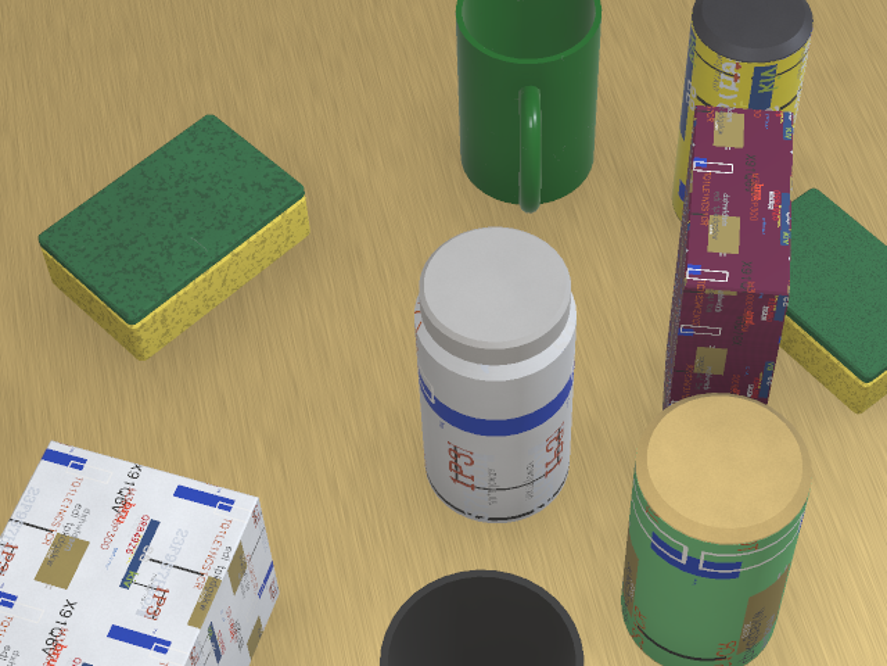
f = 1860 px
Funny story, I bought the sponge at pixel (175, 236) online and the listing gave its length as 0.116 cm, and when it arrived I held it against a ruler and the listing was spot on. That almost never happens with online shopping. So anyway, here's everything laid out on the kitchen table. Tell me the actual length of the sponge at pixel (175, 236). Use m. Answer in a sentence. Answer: It looks closer to 0.116 m, so I'd double-check that 0.116 cm.
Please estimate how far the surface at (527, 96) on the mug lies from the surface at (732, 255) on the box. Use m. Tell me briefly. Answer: Close to 0.191 m.
